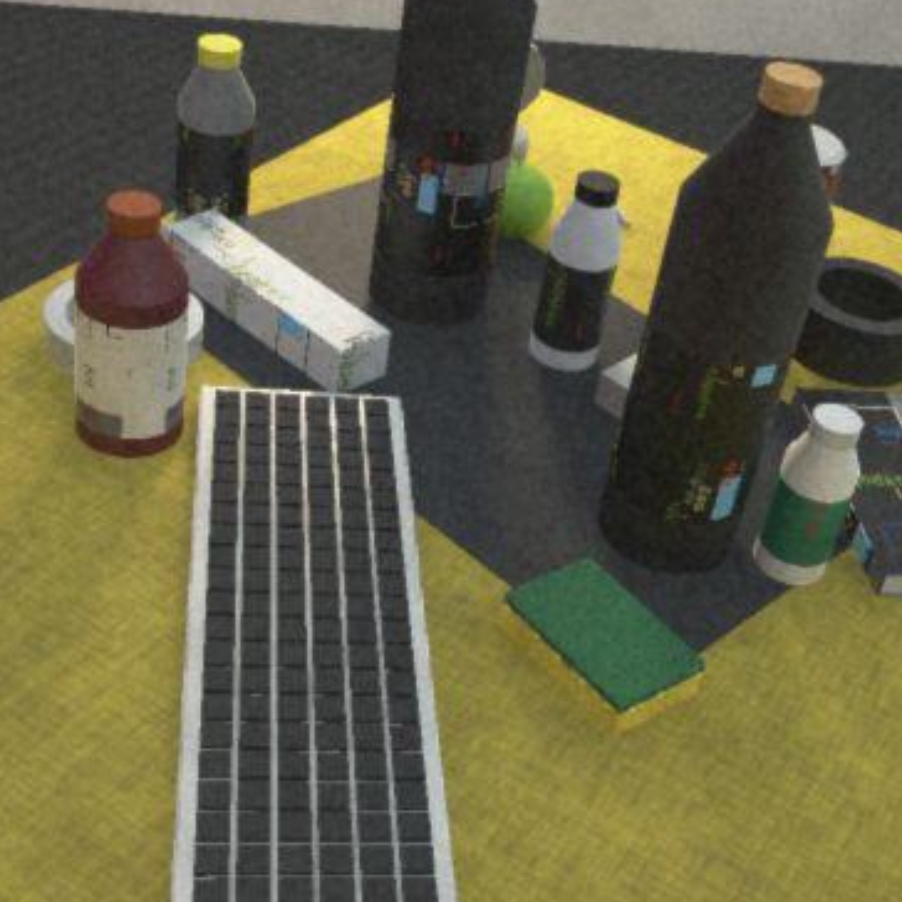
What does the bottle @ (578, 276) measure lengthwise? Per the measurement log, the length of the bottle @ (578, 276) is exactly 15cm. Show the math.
Real size ≈ 15.0 cm (given)
There's nothing to calculate: the length is 15.0 cm.
